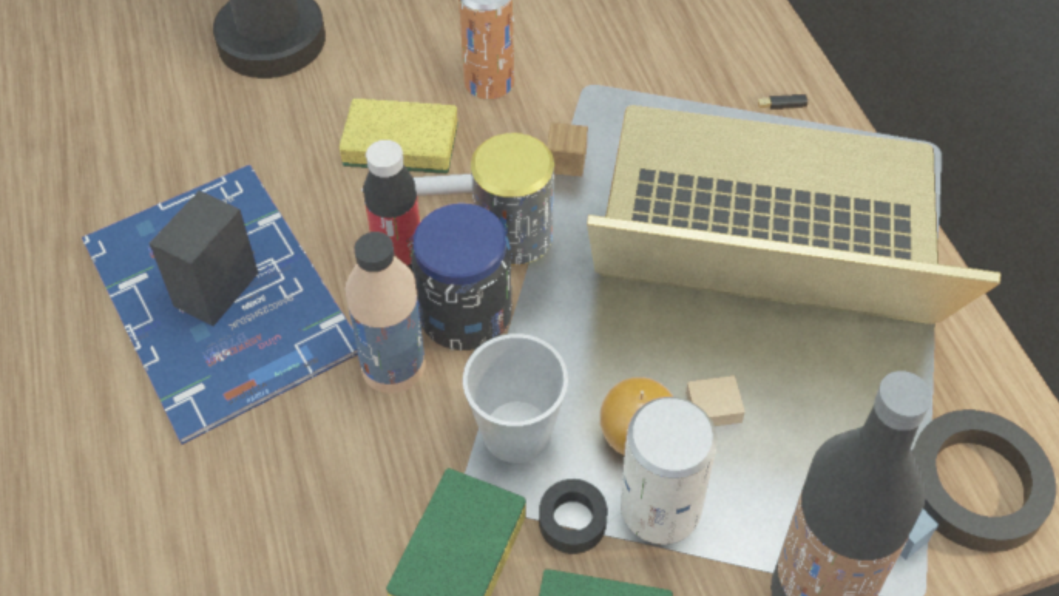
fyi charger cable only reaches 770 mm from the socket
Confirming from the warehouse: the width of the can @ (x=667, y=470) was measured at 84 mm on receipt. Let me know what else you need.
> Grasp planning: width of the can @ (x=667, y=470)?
84 mm.
